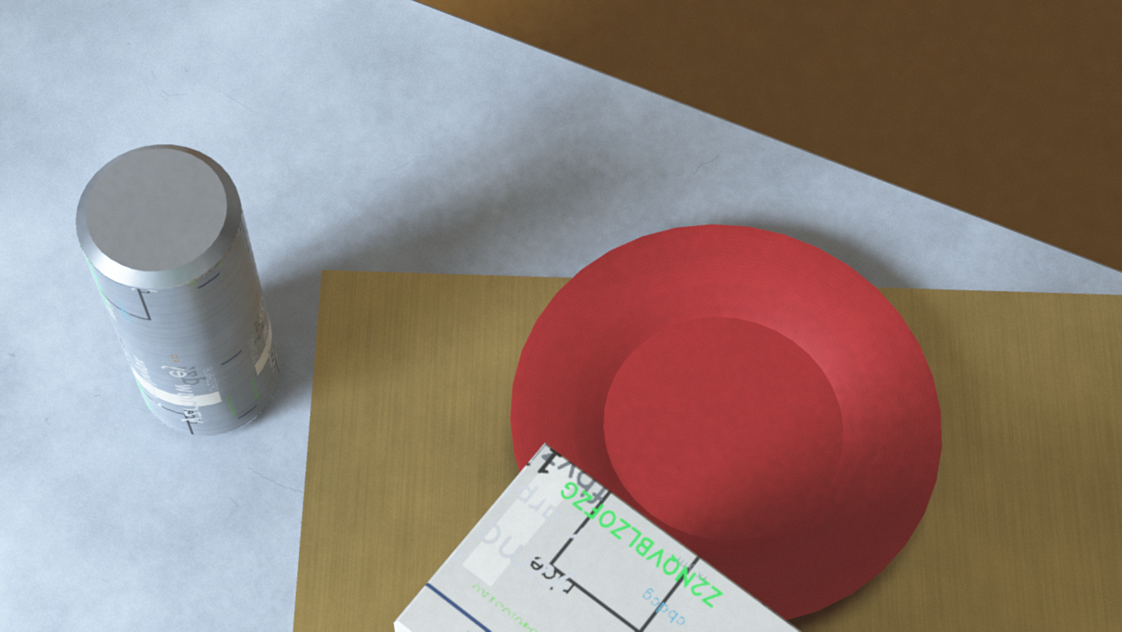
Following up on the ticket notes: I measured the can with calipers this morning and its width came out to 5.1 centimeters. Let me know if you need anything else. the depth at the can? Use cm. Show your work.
Real size: about 5.1 cm (your figure)
Edge pixels: (109, 314), (255, 265)
Size in pixels = sqrt((255 - 109)^2 + (314 - 265)^2) = 154 px
Focal length: about 1940 px
Depth = focal length * real size / size in pixels = 1940 * 5.1 / 154 = 64.2 cm
